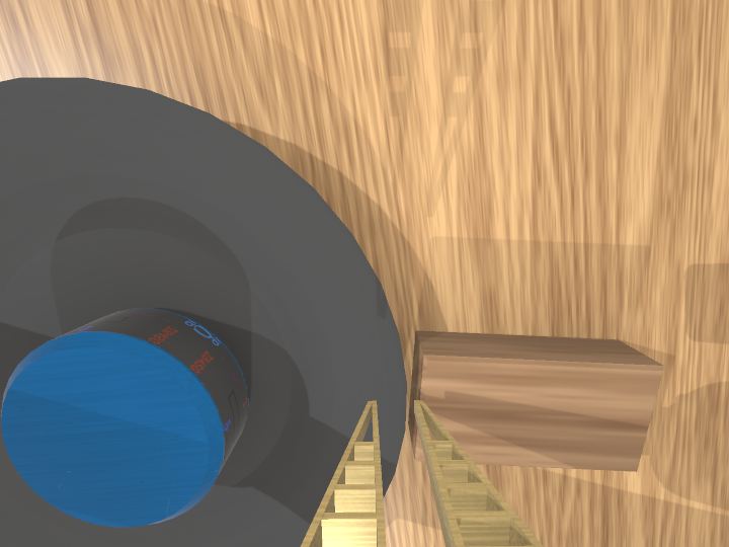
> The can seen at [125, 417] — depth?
4.8 inches
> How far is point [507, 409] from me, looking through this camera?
5.2 inches
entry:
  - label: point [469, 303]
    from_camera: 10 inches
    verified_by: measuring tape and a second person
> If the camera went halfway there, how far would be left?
5 inches
